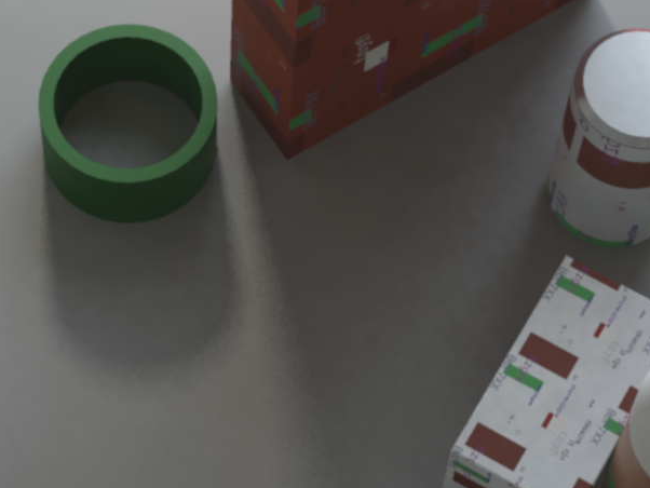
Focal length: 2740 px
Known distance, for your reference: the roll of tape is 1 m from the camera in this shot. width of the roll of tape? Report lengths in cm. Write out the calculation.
Distance ≈ 100.0 cm (from the question)
Opposite edges: (40, 123), (216, 123)
Size in pixels = 216 - 40 = 176 px
Actual size = distance · size in pixels / focal length = 100.0 · 176 / 2740 = 6.4 cm
